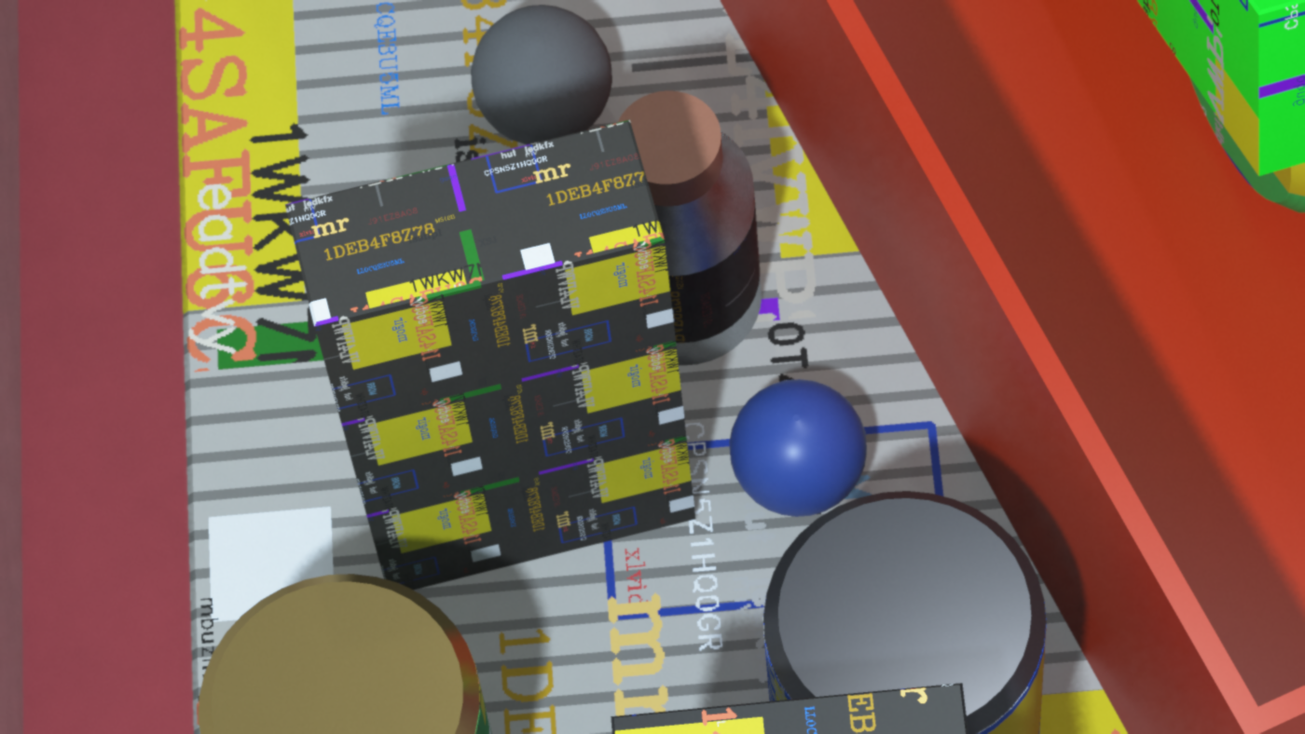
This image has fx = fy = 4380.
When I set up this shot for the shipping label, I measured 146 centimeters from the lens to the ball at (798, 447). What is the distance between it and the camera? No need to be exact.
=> 146 centimeters
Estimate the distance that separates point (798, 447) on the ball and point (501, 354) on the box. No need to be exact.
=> 14 centimeters
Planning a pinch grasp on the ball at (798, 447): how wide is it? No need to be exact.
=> 5 centimeters
